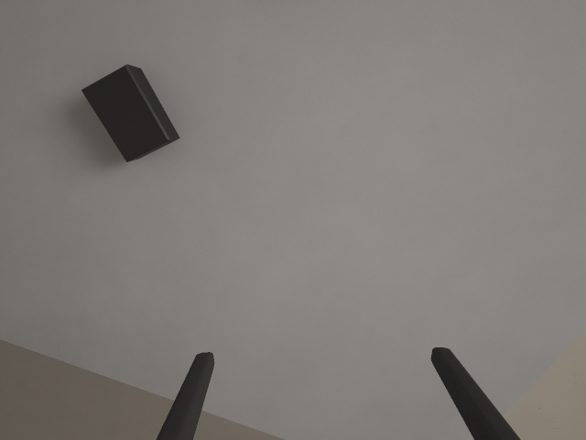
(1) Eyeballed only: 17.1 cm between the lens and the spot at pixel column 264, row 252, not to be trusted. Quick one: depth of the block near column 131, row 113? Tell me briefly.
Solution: About 13.8 cm.
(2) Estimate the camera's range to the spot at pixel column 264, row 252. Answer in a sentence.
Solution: I'd estimate 17.6 cm.
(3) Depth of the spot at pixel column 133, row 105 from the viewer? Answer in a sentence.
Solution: The depth is 13.7 cm.
